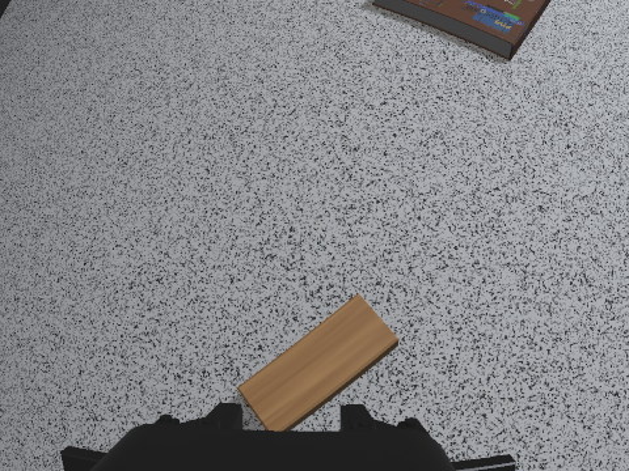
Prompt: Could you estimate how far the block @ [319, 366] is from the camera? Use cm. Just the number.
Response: 22.1

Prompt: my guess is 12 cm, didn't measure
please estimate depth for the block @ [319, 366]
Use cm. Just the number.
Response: 22.1

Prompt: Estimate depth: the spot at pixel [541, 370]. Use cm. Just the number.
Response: 22.1

